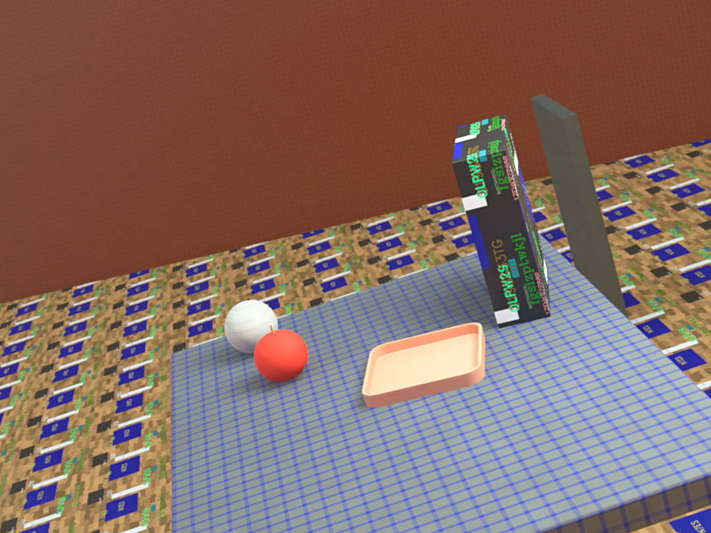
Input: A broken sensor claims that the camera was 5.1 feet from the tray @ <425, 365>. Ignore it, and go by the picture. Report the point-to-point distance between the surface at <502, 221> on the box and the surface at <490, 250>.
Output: about 0.1 feet
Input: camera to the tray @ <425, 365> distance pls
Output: about 4.9 feet
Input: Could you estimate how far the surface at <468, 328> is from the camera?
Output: about 5.1 feet
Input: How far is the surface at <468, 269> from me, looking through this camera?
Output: about 5.8 feet
